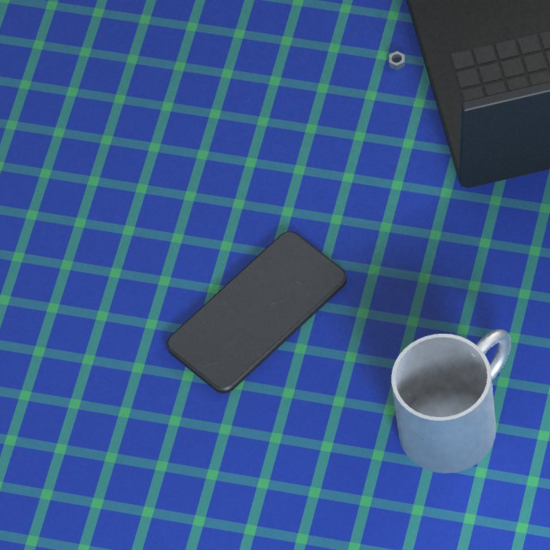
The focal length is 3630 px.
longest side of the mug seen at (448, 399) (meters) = 0.11
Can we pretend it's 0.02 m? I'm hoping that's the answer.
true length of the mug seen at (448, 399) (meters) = 0.11
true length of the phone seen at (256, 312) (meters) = 0.15
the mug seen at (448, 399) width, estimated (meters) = 0.08
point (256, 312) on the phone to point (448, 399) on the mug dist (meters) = 0.17
